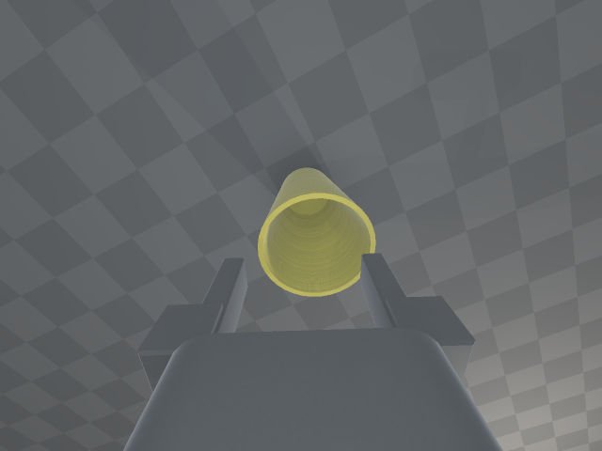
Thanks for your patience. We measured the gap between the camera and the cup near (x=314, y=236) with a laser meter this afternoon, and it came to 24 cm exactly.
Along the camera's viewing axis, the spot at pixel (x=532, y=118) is 25 cm out.
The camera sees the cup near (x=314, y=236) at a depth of 24 cm.
